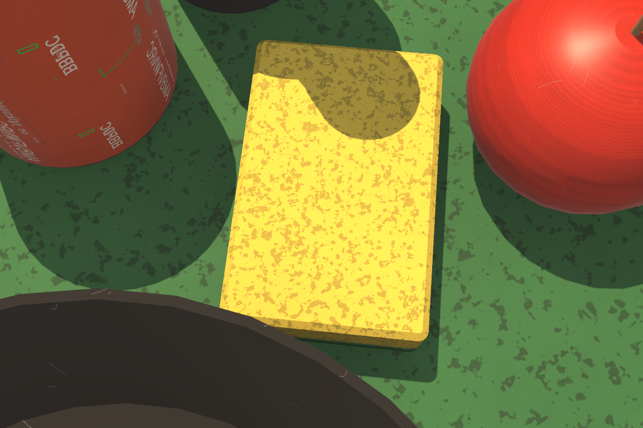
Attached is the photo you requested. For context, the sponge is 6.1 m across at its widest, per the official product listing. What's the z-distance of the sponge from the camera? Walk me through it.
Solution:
6.1 m can't be right, so I'll go by the picture.
Real size ≈ 6.1 cm
Edge pixels: (236, 187), (435, 204)
Size in pixels = √((435 - 236)² + (204 - 187)²) = 200 px
Focal length ≈ 750 px
Distance = focal length · real size / size in pixels = 750 · 6.1 / 200 = 22.9 cm
